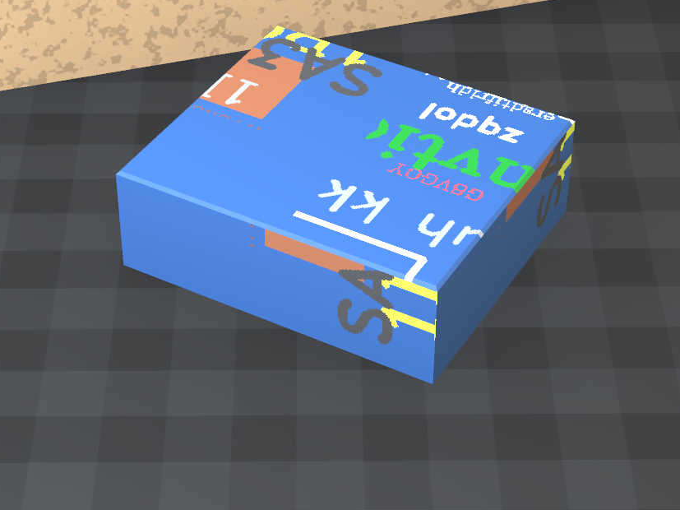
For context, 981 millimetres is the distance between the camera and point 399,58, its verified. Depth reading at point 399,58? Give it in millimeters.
981 millimetres

